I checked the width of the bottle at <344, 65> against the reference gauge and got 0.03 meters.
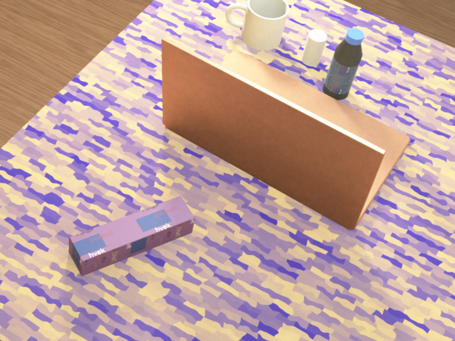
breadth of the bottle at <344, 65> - 0.03 meters
